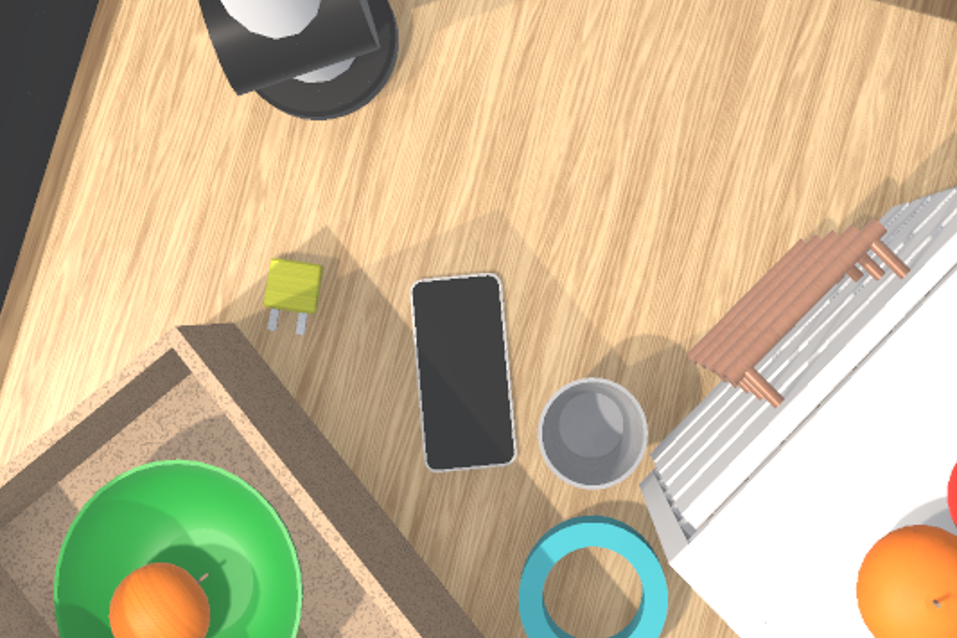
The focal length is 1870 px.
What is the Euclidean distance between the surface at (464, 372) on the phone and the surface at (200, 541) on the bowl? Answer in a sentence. The segment joining the surface at (464, 372) on the phone and the surface at (200, 541) on the bowl has a length of 0.23 metres.
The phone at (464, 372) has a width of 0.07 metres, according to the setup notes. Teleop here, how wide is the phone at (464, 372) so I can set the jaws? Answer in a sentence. The true width of the phone at (464, 372) is 0.07 metres.
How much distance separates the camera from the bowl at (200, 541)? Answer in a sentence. The bowl at (200, 541) is at a depth of 1.34 metres.
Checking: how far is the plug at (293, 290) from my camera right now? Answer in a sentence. The distance between the lens and the plug at (293, 290) is 1.4 metres.
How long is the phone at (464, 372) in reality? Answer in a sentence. The true length of the phone at (464, 372), not its pixel size, is 0.14 metres.
